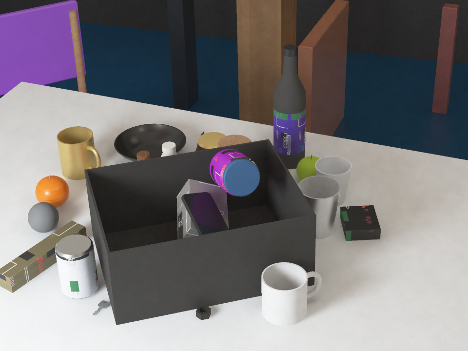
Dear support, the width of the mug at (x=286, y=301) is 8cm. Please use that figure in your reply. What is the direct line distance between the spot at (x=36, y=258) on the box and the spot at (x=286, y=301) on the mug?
roughly 45cm
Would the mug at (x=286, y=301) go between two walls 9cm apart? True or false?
true
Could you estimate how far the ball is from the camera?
roughly 171cm
